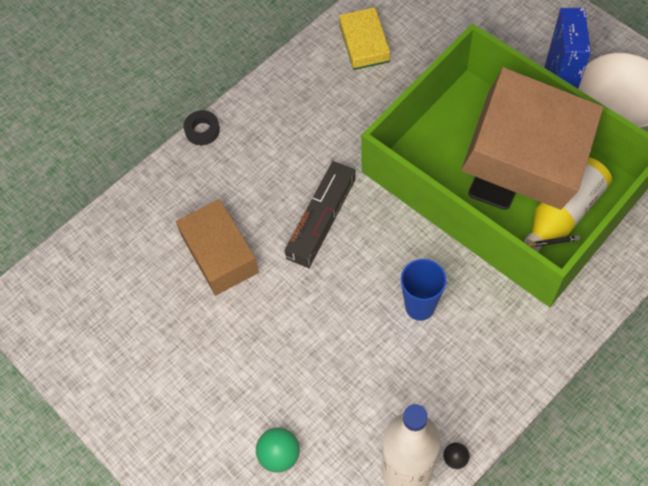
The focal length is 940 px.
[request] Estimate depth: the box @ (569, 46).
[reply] 1.53 metres
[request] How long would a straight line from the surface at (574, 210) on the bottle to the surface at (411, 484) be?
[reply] 0.53 metres
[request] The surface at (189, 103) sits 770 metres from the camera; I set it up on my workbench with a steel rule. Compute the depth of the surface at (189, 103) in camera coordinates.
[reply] 770 metres can't be right. It looks like about 2.49 metres.
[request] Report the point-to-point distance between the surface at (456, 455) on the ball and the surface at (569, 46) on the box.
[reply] 0.68 metres
